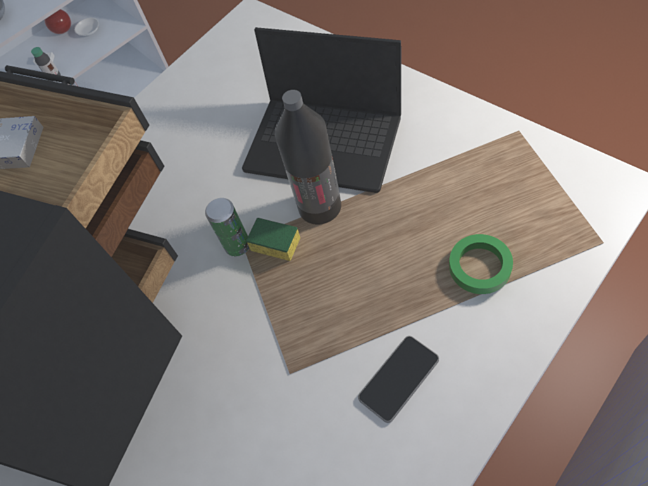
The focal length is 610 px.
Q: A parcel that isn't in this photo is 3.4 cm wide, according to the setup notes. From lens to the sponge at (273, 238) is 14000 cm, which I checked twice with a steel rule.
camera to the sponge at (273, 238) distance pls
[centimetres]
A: Roughly 115.3 cm. The 14000 cm figure must have the wrong number or unit.
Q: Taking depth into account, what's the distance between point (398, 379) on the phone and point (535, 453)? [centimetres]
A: My estimate is 78 cm.
